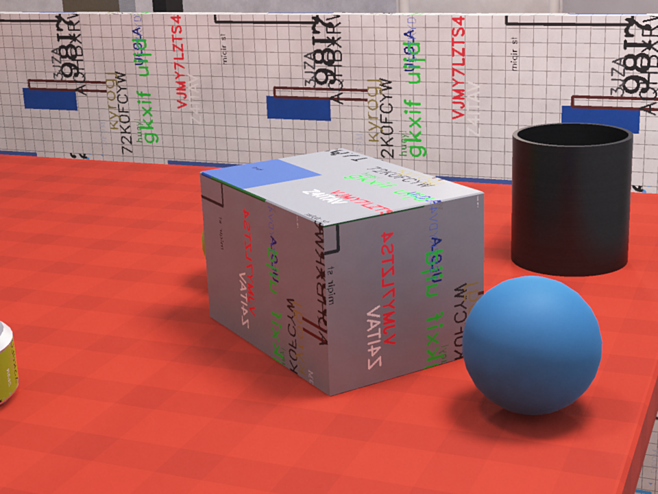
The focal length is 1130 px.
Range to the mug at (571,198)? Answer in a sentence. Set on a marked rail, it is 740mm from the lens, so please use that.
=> No need to estimate: it's 740mm.
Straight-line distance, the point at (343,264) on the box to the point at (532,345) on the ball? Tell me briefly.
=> 106mm
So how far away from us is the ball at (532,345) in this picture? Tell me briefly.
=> 523mm from the camera.
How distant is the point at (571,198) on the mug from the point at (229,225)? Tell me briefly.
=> 233mm
